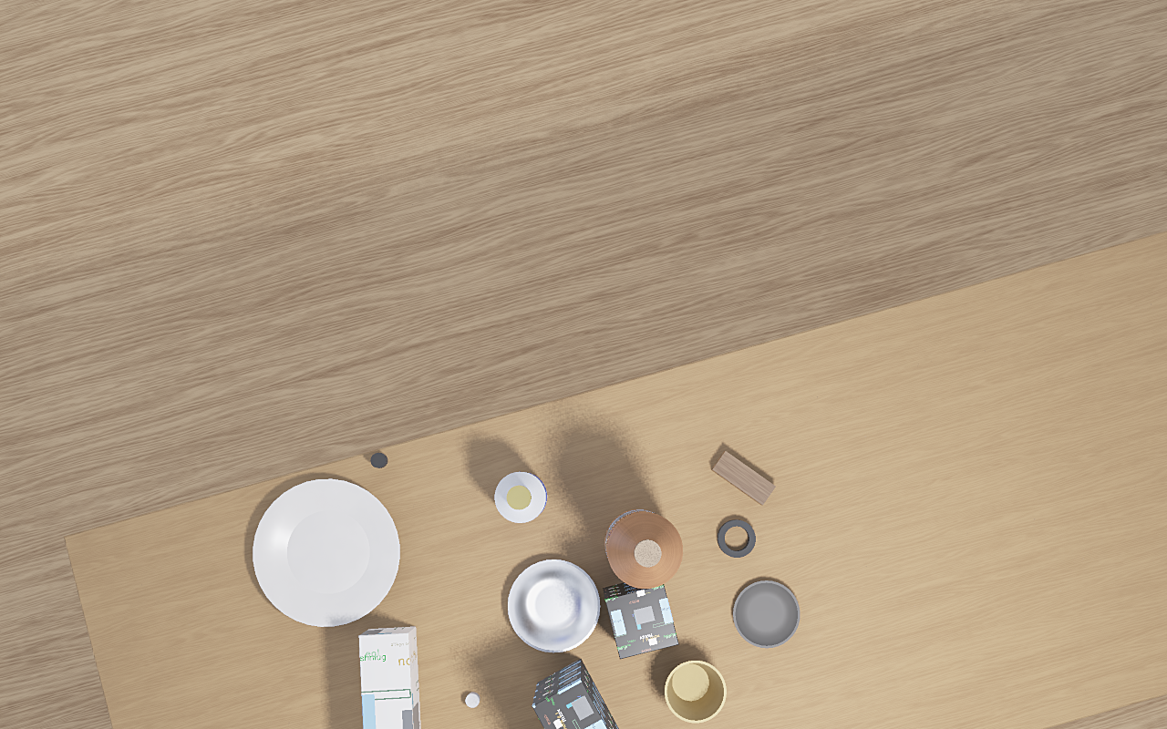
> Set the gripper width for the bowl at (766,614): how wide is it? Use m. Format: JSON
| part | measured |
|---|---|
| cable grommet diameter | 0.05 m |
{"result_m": 0.09}
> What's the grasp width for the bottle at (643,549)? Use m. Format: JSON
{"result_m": 0.09}
